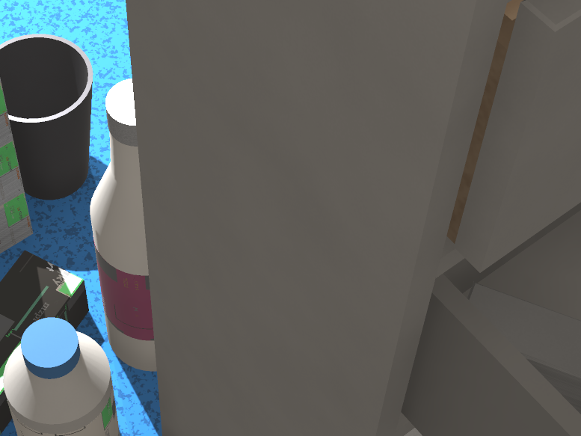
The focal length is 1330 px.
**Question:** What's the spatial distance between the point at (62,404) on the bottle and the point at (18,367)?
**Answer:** about 31 millimetres

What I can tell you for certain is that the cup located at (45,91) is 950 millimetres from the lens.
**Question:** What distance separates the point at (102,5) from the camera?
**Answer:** about 1071 millimetres

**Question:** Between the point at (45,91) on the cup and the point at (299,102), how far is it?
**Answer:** about 541 millimetres

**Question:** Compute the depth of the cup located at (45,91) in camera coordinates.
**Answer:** 950 millimetres

